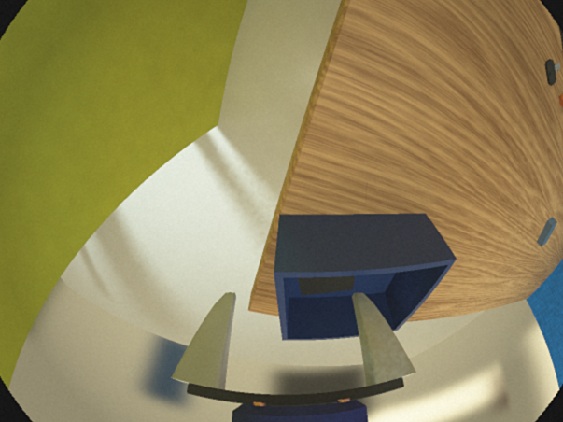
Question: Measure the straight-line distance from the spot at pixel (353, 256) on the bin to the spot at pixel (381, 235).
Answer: 2.8 cm

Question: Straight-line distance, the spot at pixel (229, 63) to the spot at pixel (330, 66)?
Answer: 82.6 cm

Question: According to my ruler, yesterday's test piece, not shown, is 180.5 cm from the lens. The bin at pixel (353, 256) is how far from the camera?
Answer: 10.9 cm

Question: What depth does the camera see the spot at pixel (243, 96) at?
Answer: 76.9 cm

